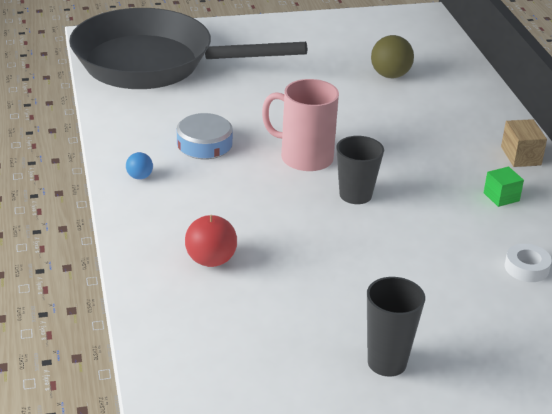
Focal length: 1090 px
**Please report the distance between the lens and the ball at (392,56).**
182cm

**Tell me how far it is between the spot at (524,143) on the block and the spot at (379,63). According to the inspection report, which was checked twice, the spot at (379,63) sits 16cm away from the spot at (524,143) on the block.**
16cm

